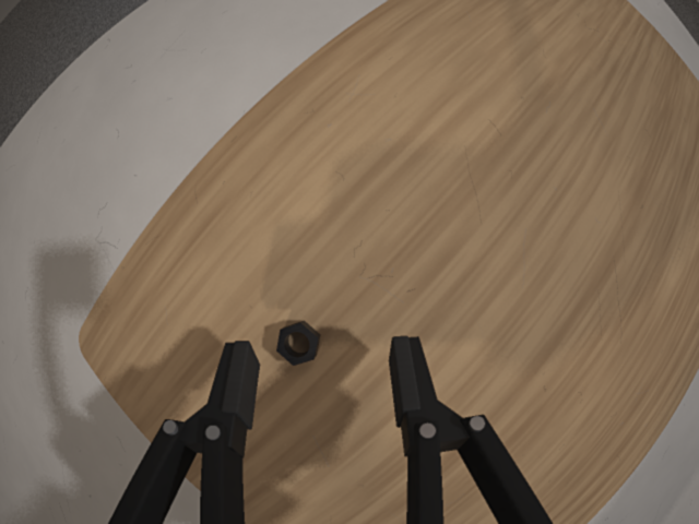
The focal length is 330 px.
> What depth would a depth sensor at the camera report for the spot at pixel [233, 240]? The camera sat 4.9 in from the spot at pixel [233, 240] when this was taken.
4.9 in
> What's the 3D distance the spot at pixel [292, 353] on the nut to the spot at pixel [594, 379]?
5.4 in
